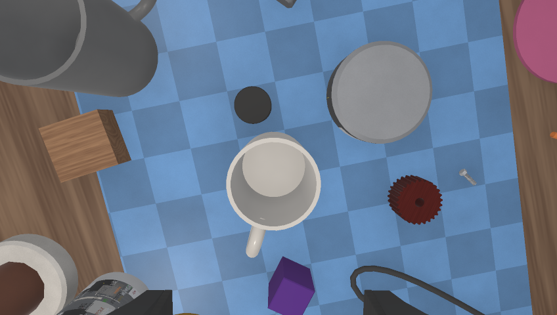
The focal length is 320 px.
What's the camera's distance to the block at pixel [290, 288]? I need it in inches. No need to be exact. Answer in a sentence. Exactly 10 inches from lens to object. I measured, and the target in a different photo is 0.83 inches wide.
The camera is 10 inches from the block at pixel [290, 288].
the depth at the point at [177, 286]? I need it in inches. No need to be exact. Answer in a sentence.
The depth is 12 inches.
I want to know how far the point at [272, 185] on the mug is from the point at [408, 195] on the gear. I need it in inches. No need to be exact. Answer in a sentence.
I get 4 inches.
